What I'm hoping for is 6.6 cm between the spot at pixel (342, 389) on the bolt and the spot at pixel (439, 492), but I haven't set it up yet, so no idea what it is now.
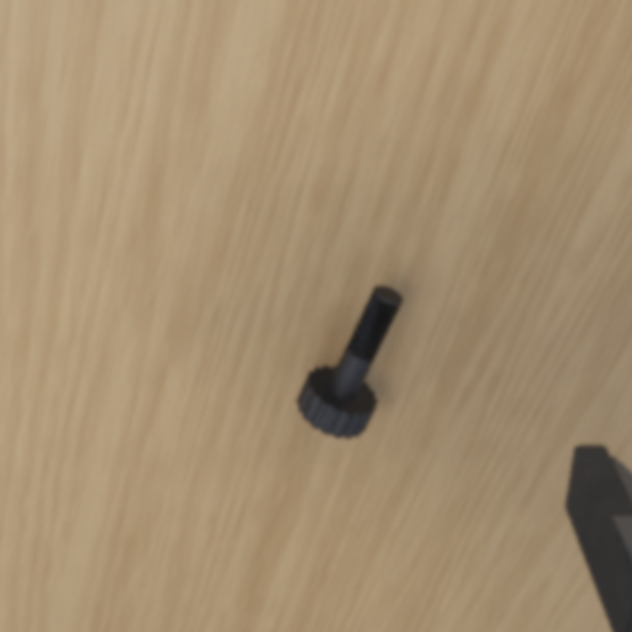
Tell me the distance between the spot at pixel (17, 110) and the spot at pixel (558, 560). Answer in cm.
24.7 cm
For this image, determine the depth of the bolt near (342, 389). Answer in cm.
25.9 cm
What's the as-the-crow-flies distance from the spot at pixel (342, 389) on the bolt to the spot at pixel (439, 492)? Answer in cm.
7 cm
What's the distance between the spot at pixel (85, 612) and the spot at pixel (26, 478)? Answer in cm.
6.9 cm
